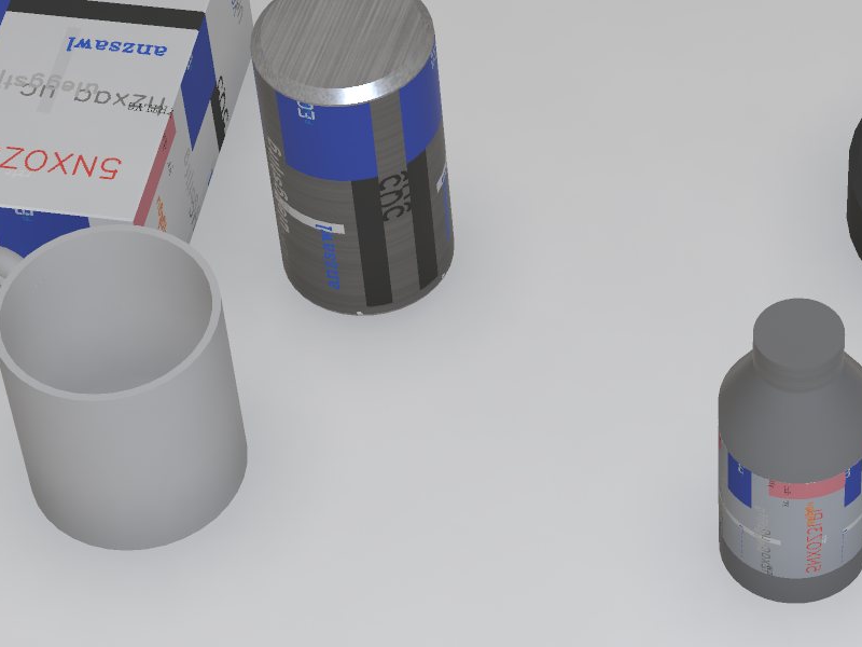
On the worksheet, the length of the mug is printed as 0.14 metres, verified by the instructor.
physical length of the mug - 0.14 metres.
